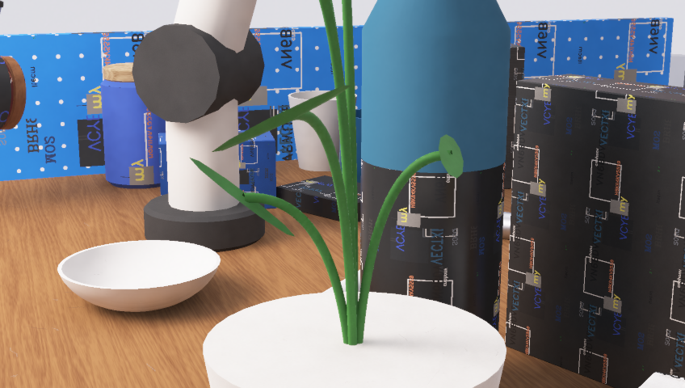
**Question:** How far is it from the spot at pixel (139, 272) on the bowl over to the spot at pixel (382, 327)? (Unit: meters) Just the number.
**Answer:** 0.456

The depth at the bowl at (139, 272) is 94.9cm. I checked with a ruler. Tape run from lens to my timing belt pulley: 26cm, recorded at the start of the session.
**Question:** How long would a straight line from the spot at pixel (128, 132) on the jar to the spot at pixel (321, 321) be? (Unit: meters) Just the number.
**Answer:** 0.842

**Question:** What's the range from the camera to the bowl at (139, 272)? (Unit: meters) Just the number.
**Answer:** 0.949

